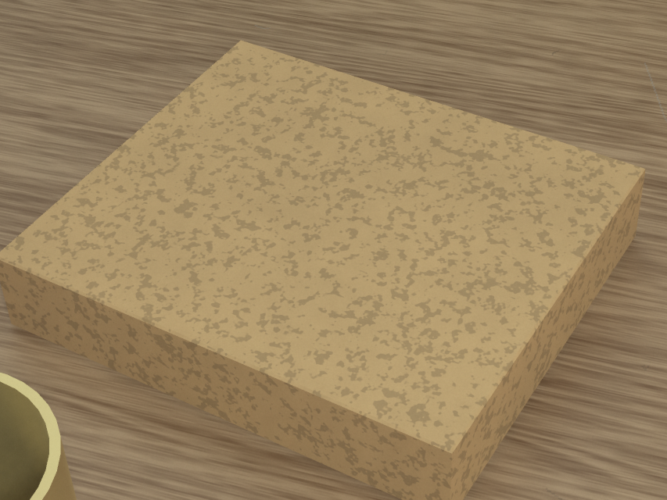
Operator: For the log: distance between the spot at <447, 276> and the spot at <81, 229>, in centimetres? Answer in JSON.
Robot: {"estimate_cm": 13.4}
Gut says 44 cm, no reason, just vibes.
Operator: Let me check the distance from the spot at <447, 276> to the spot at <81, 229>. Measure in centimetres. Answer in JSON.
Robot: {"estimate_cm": 13.4}
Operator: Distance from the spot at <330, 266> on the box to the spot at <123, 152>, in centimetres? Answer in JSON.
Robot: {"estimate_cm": 10.5}
